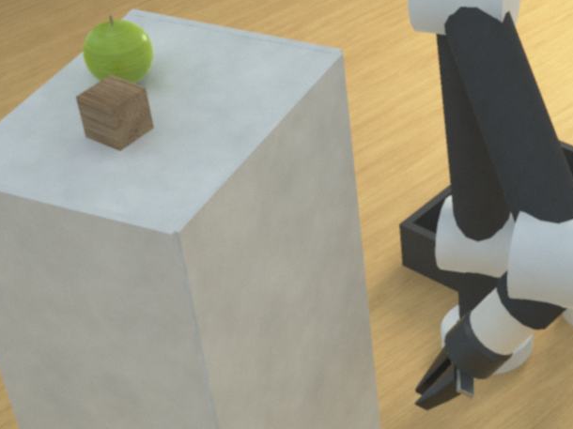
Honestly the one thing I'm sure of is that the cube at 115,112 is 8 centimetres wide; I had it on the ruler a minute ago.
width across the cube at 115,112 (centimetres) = 8
